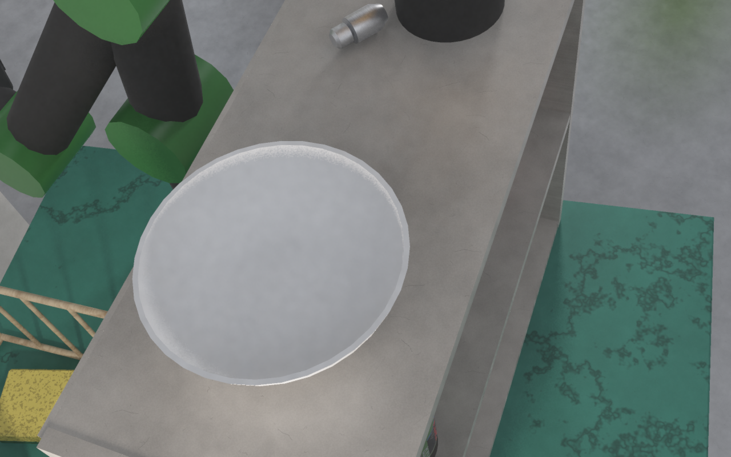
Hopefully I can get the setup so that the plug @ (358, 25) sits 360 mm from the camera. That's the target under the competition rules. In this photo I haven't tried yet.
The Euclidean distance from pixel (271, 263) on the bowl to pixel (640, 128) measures 1593 mm.
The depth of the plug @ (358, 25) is 565 mm.
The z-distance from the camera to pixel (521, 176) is 717 mm.
